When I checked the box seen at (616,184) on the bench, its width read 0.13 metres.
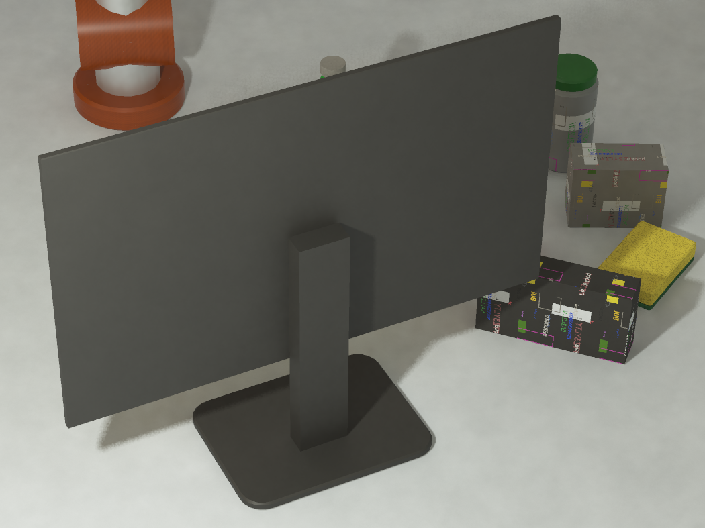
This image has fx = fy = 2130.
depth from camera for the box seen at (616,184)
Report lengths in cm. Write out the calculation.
True size ≈ 13.0 cm (as stated)
Opposite edges: (566, 185), (666, 185)
Size in the image = 666 - 566 = 100 px
Distance = focal length * true size / size in the image = 2130 * 13.0 / 100 = 276.9 cm
